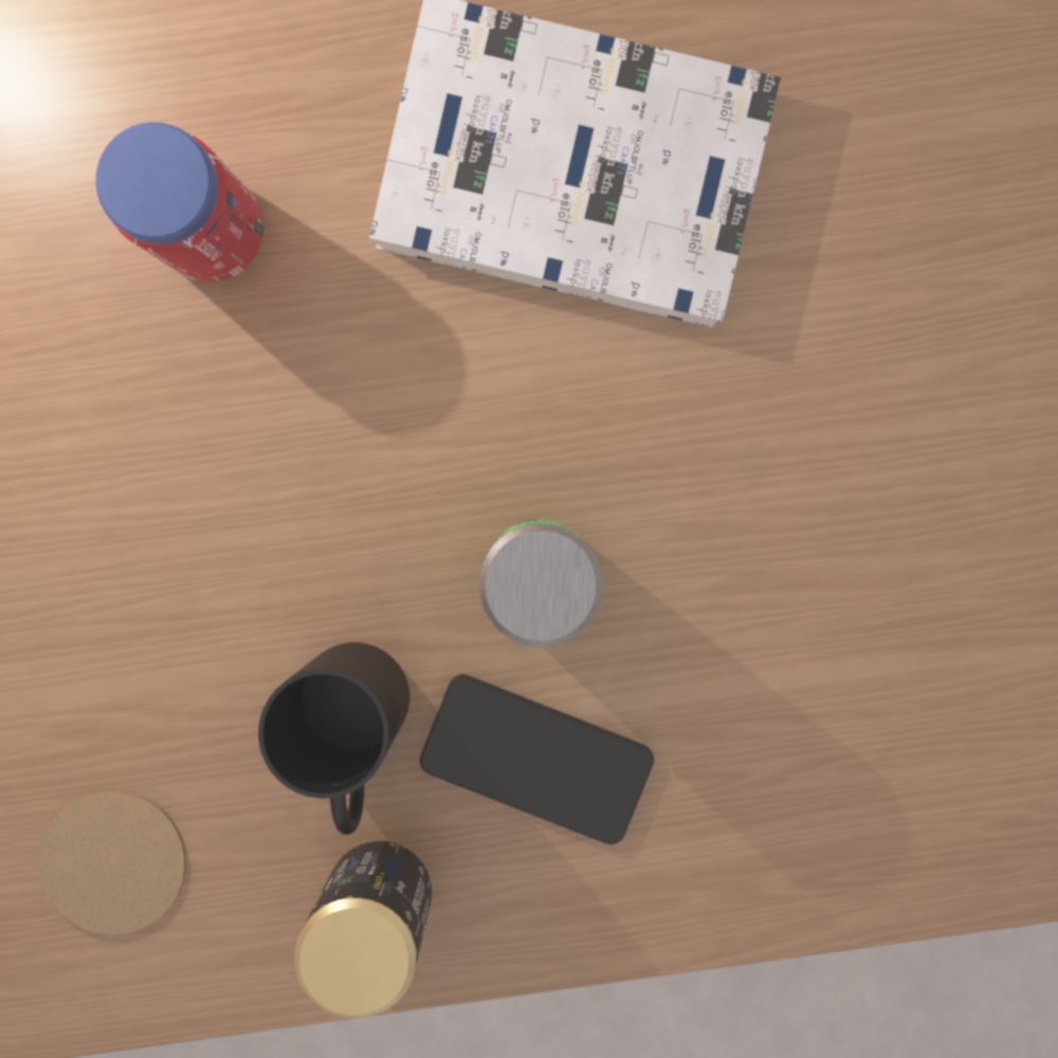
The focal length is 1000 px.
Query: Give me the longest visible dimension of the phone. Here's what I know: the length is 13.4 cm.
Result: 13.4 cm
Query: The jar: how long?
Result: 10.3 cm
